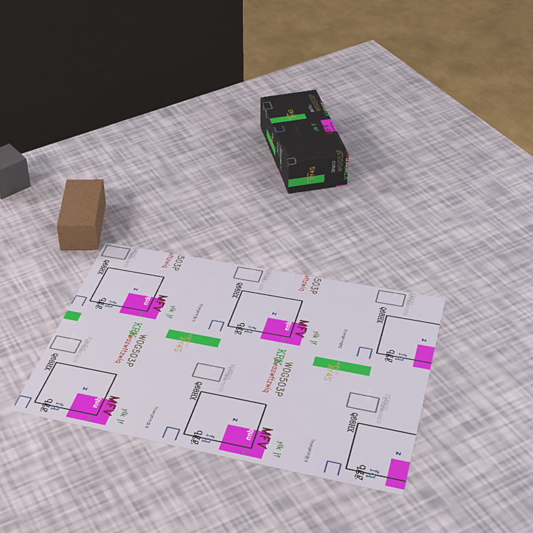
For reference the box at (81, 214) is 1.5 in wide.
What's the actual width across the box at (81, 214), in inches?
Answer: 1.5 in
